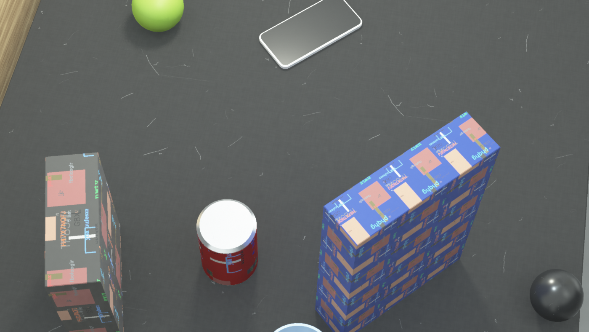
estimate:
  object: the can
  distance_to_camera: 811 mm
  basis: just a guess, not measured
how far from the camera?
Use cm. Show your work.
True span ≈ 7.2 cm
Edges: (198, 243), (257, 241)
Span in pixels = sqrt((257 - 198)^2 + (243 - 241)^2) = 59 px
Focal length ≈ 1070 px
Distance = focal length * true span / span in pixels = 1070 * 7.2 / 59 = 130.6 cm
